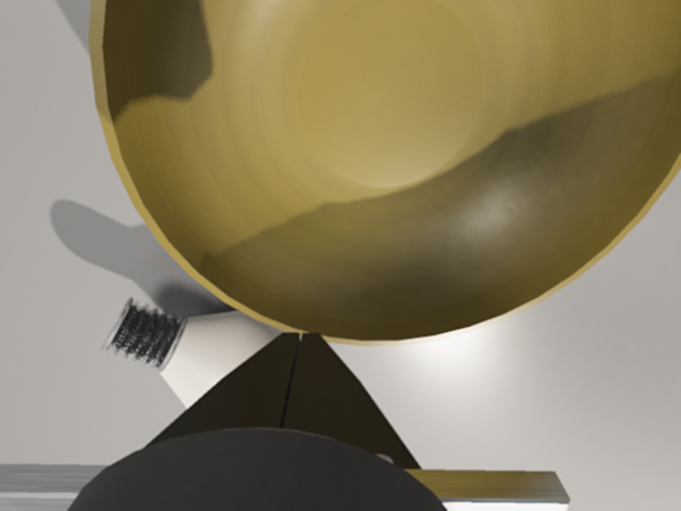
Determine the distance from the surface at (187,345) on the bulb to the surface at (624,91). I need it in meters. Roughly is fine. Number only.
0.19
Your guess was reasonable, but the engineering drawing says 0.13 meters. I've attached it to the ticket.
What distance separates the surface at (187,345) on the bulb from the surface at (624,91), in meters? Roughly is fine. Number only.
0.13
